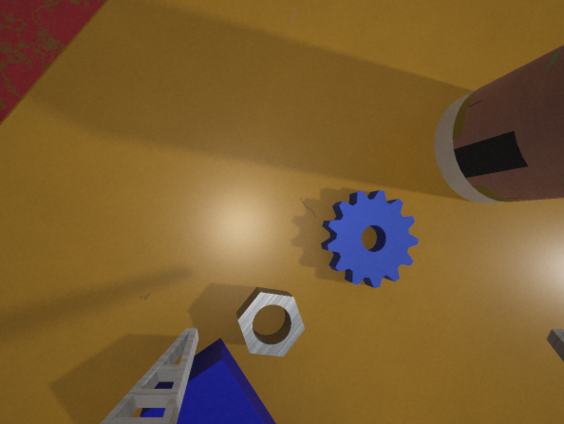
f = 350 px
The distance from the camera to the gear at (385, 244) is 16.8 cm.
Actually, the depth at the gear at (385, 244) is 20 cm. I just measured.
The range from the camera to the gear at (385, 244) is 20 cm.
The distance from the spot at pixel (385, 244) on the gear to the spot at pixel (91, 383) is 16.9 cm.
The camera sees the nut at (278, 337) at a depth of 18.9 cm.
